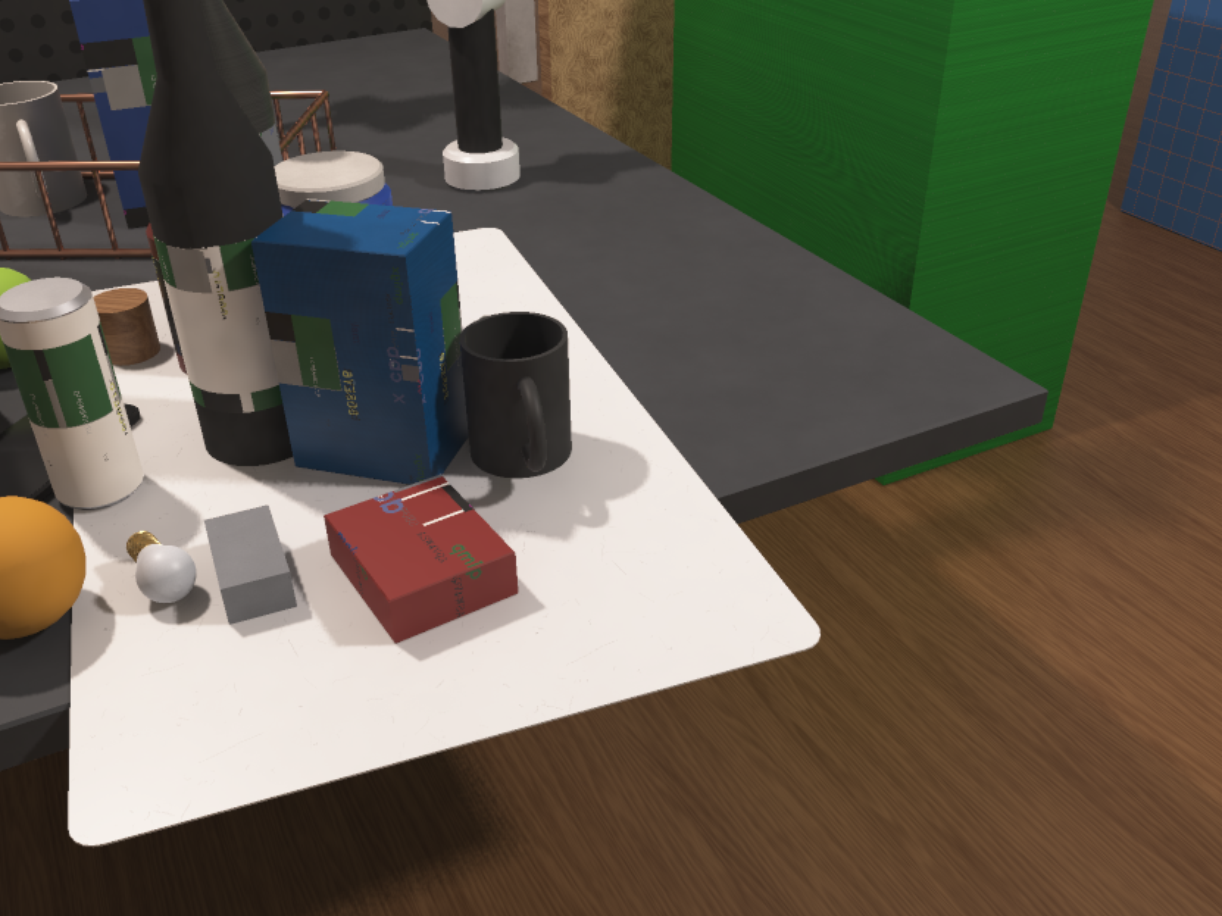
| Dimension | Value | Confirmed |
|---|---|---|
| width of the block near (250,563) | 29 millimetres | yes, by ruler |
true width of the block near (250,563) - 29 millimetres
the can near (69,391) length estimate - 113 millimetres
